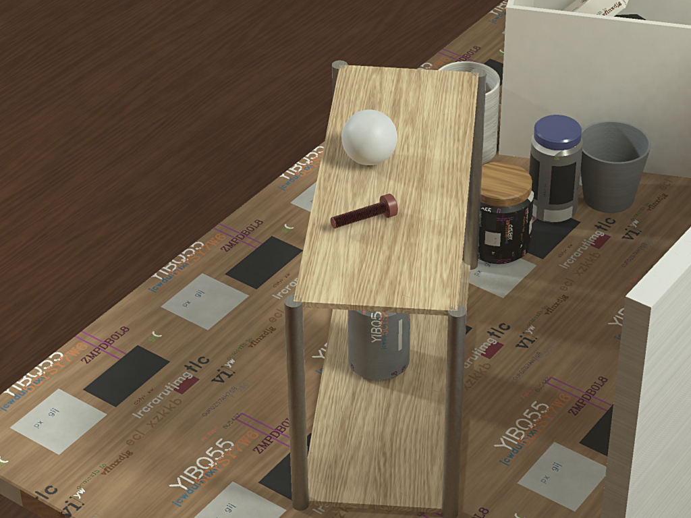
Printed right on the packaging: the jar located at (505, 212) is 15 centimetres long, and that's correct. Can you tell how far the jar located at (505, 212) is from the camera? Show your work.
Physical size = 15.0 cm (your figure)
Edge pixels: (504, 263), (508, 162)
Size in pixels = sqrt((508 - 504)^2 + (263 - 162)^2) = 101 px
Focal length ≈ 1860 px
Depth = focal length * physical size / size in pixels = 1860 * 15.0 / 101 = 276.2 cm
